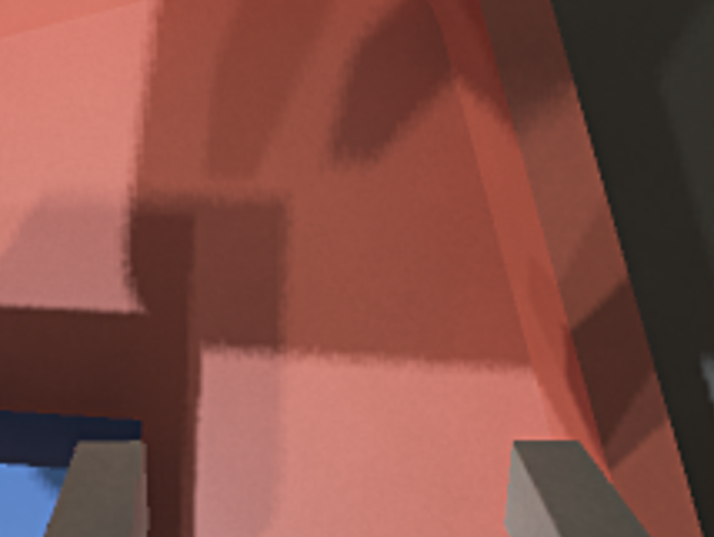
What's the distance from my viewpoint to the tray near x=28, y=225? around 122 millimeters
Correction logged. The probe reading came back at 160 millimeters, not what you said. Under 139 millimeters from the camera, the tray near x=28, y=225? no
